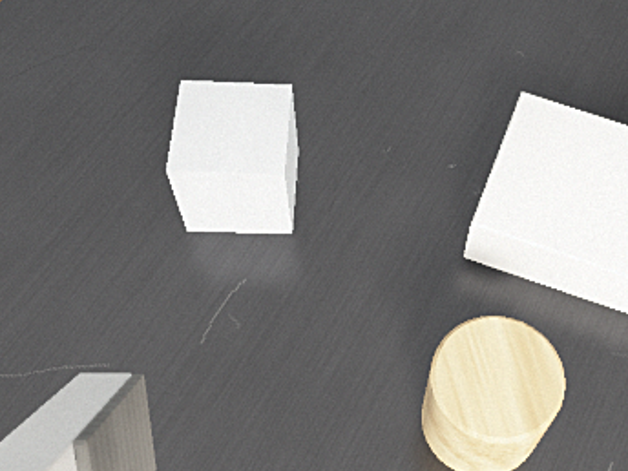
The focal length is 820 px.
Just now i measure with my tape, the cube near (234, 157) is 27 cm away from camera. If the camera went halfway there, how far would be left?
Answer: 13.5 cm.
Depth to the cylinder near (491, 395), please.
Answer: 22.2 cm.
